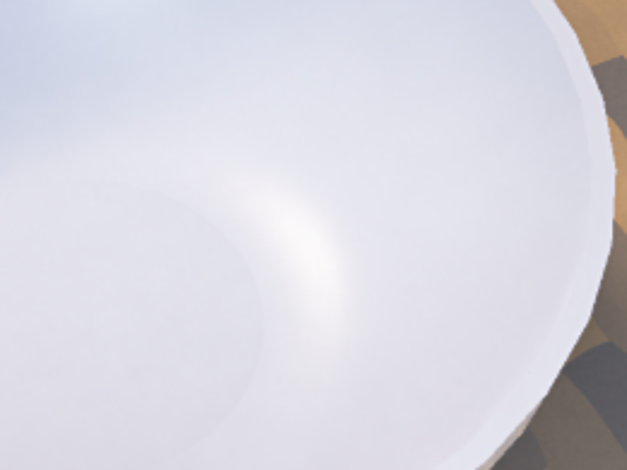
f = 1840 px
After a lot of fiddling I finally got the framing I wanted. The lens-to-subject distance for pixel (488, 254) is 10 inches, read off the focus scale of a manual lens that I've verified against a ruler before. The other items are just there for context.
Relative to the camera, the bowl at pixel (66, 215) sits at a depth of 10.9 inches.
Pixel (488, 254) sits 10 inches from the camera.
